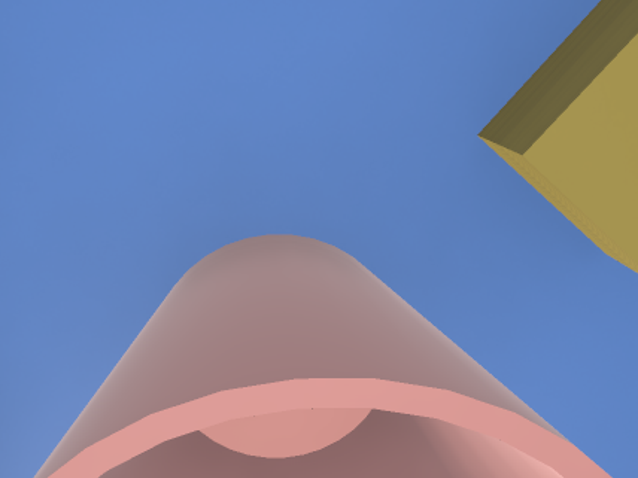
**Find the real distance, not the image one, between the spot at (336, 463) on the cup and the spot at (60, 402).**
A string stretched from the spot at (336, 463) on the cup to the spot at (60, 402) would measure 0.063 meters.

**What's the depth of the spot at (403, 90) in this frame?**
Along the camera's viewing axis, the spot at (403, 90) is 0.146 meters out.

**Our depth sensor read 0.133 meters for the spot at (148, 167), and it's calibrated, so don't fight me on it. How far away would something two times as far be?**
It works out to 0.266 meters.

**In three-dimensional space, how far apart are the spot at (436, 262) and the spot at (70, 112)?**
From the spot at (436, 262) to the spot at (70, 112) it is 0.076 meters.

